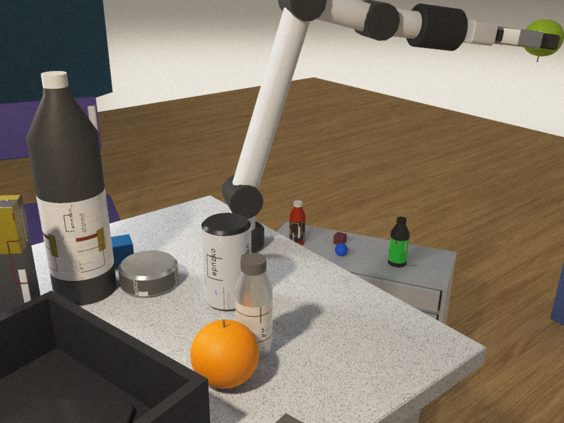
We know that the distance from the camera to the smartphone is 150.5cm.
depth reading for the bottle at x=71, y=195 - 74.8cm
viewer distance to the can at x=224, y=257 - 76.6cm
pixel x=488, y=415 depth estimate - 188.6cm
